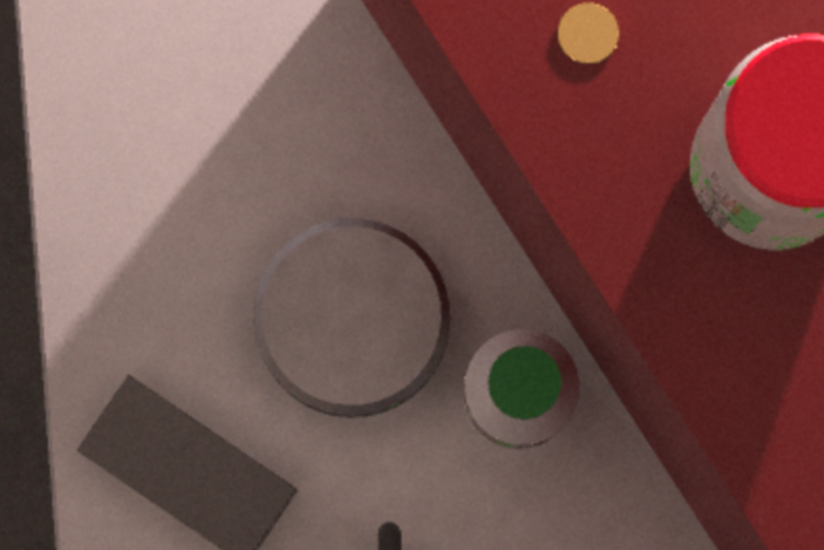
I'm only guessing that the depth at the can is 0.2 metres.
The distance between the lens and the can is 1.6 metres.
